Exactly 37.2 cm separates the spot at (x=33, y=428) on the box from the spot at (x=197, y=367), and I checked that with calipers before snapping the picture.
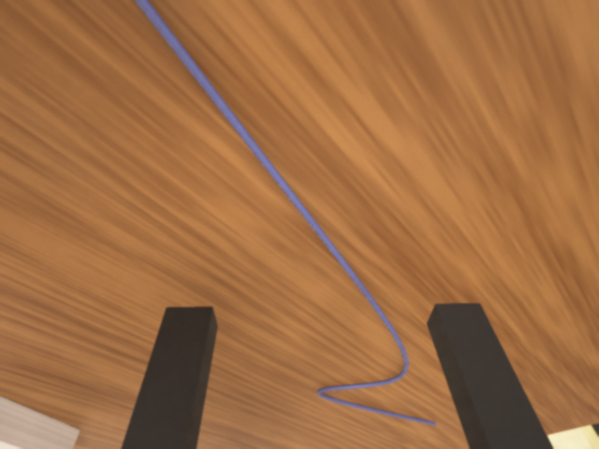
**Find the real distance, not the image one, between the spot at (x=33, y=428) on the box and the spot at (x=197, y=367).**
37.2 cm

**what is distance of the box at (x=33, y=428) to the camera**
33.1 cm

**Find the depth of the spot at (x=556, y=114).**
15.1 cm

